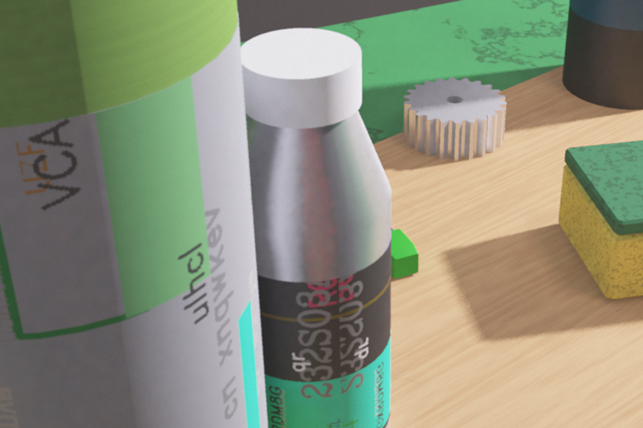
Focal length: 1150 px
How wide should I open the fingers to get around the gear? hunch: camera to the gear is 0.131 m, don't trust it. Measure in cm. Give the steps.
Distance from the camera ≈ 50.5 cm
Endpoints: (403, 118), (505, 118)
Apparent span = 505 - 403 = 102 px
Actual span = distance from the camera * apparent span / focal length = 50.5 * 102 / 1150 = 4.5 cm
